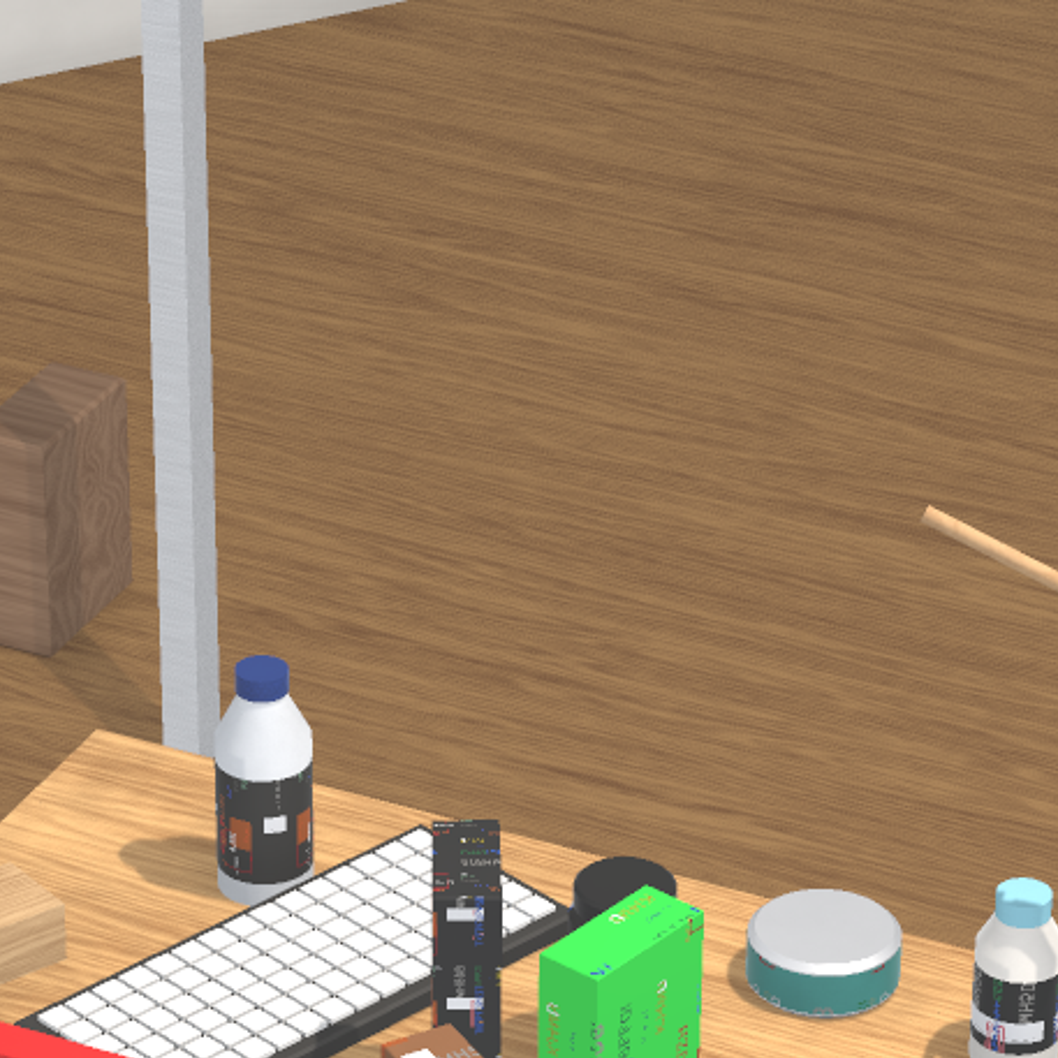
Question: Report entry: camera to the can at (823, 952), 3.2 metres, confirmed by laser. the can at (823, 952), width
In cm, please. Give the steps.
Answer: Depth ≈ 320.0 cm (your figure)
Opposite edges: (746, 953), (899, 953)
Apparent size = 899 - 746 = 153 px
Focal length ≈ 5770 px
True size = depth × apparent size / focal length = 320.0 × 153 / 5770 = 8.5 cm
